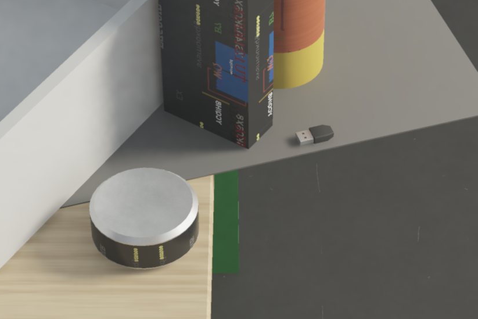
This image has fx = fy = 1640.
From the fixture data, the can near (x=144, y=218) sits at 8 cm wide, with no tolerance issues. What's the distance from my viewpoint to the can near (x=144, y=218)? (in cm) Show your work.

True span ≈ 8.0 cm (as stated)
Opposite edges: (90, 218), (198, 218)
Span in the image = 198 - 90 = 108 px
Distance from the camera = focal length · true span / span in the image = 1640 · 8.0 / 108 = 121.5 cm
